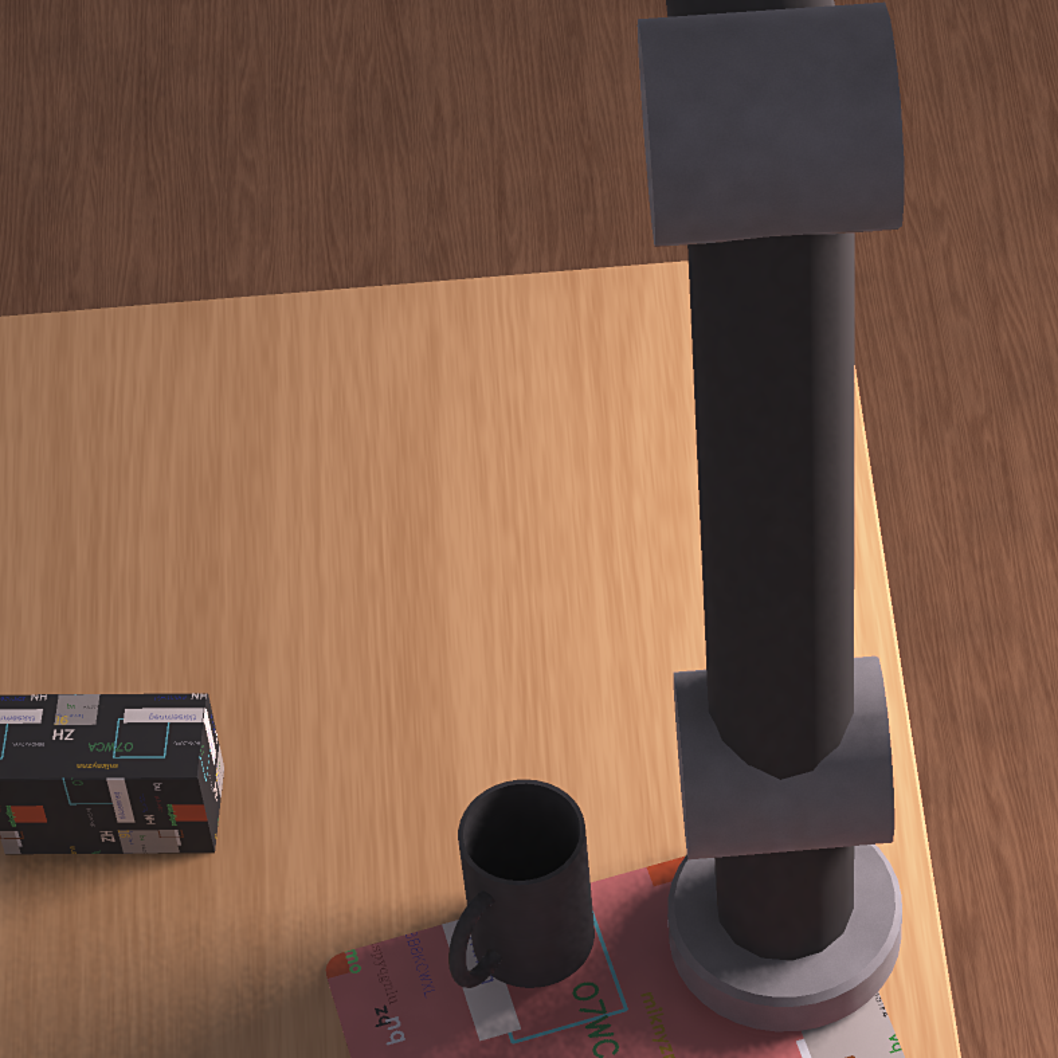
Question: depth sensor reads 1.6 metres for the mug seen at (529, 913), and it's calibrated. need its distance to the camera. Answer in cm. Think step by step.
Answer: Distance ≈ 160.0 cm (from the question)
No estimate is needed, so the answer is 160.0 cm.
